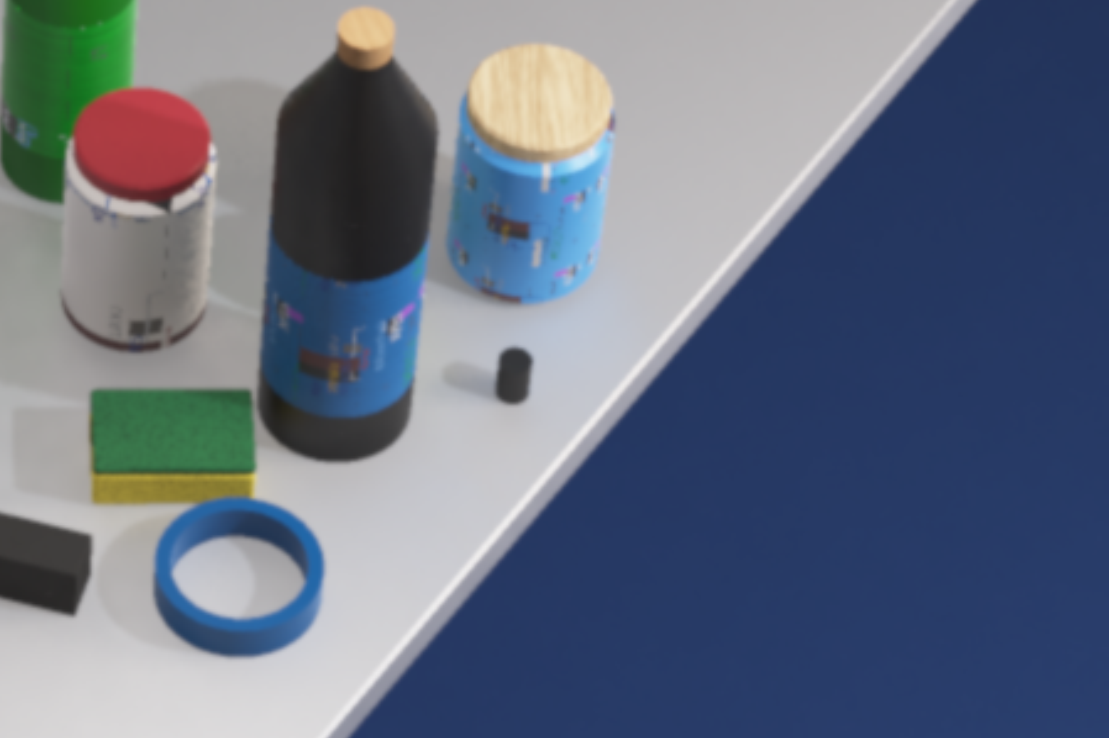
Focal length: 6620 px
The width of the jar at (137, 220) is 8 centimetres.
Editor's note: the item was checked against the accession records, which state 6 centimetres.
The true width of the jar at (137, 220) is 6 centimetres.
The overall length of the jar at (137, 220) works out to 12 centimetres.
